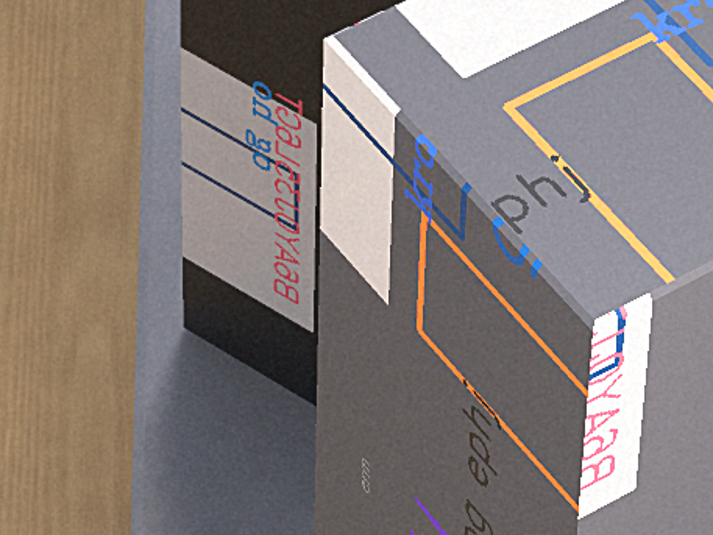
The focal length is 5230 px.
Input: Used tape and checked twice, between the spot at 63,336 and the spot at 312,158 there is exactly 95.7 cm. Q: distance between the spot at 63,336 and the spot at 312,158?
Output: 95.7 cm.
